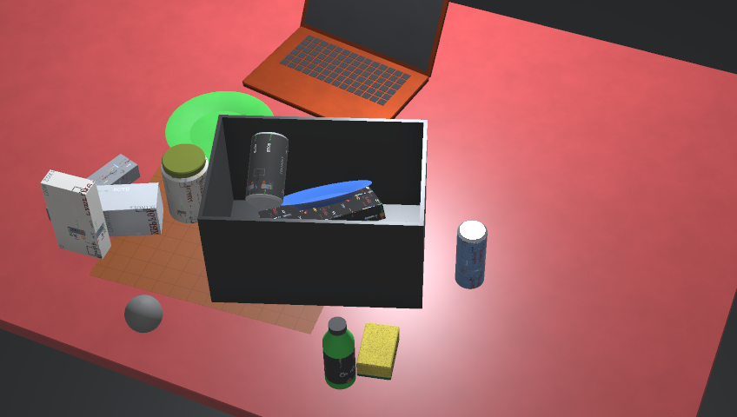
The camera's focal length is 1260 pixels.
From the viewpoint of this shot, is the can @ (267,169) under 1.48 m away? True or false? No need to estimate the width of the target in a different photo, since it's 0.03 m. False
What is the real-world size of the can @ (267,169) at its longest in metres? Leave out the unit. 0.13
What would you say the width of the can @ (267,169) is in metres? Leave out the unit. 0.06
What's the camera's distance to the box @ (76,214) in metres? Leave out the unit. 2.28
